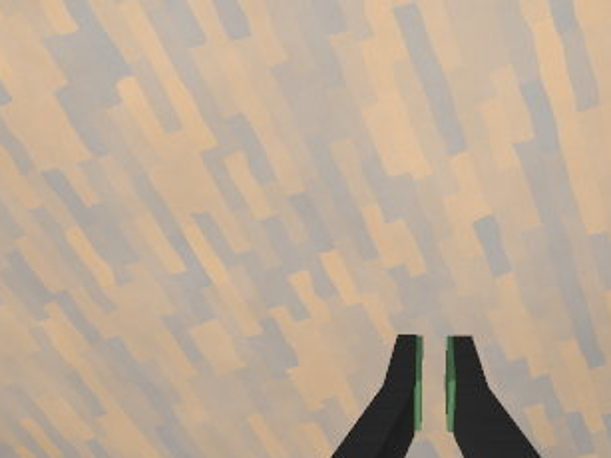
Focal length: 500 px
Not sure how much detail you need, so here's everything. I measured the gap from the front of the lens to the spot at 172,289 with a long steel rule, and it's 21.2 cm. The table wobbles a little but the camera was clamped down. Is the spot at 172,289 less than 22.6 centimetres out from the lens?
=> yes
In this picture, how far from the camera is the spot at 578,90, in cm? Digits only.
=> 14.1
